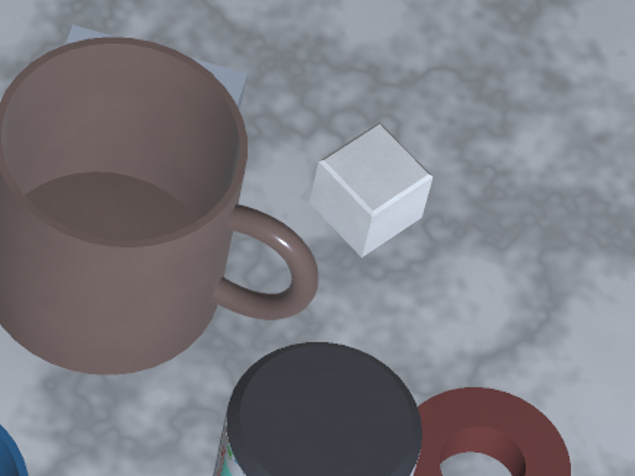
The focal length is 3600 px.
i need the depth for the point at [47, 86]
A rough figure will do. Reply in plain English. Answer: It's roughly 4 ft from the lens.
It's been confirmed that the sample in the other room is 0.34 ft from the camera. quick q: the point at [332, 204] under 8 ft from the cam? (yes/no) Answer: Yes.
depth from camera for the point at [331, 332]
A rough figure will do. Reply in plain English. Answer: Depth: 4 ft.
